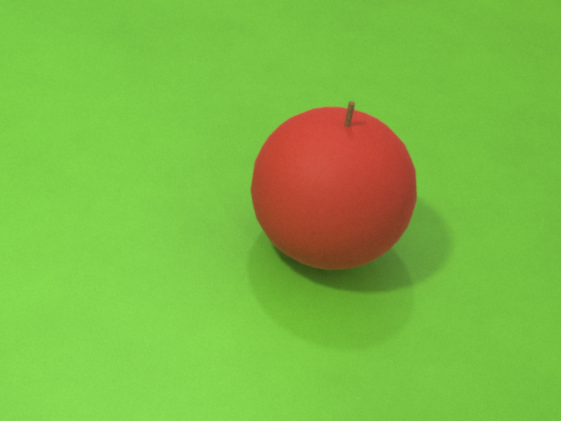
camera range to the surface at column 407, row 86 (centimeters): 55
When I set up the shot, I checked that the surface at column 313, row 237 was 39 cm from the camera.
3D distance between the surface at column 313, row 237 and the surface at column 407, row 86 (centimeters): 18
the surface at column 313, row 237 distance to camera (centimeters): 39
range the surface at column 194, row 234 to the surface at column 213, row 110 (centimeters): 9
